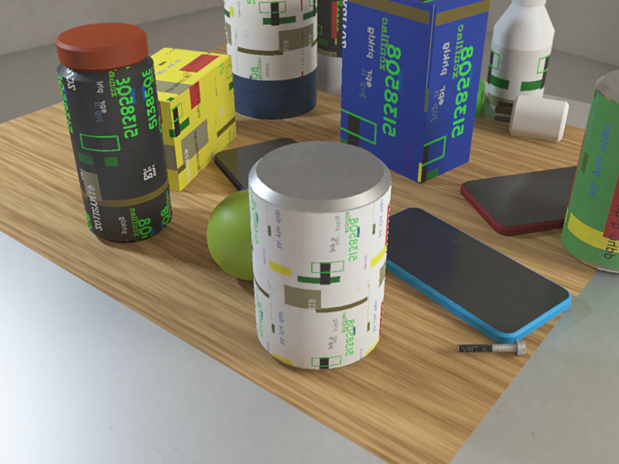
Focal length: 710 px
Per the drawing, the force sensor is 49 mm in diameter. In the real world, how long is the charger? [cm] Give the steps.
Distance from the camera ≈ 63.7 cm
Endpoints: (495, 111), (565, 122)
Span in the image = √((565 - 495)² + (122 - 111)²) = 71 px
Real span = distance from the camera · span in the image / focal length = 63.7 · 71 / 710 = 6.4 cm
